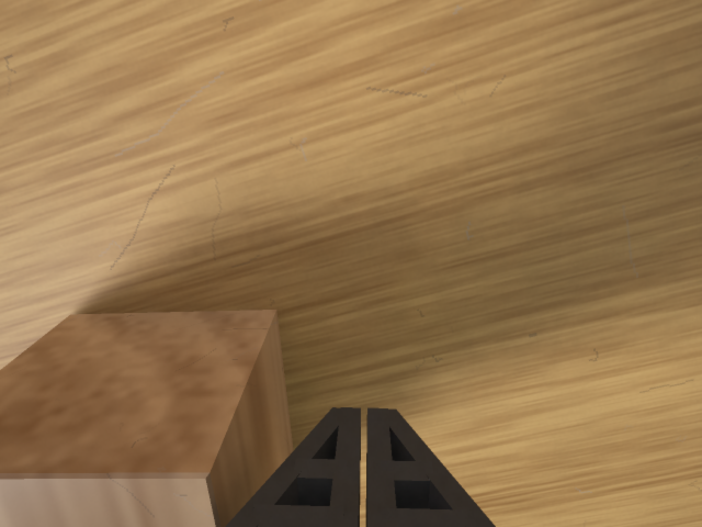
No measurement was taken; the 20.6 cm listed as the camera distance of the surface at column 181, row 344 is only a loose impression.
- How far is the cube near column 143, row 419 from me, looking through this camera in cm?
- 6.5 cm.
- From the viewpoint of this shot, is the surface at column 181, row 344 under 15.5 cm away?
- Yes.
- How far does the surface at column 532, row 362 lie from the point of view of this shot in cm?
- 9.7 cm.
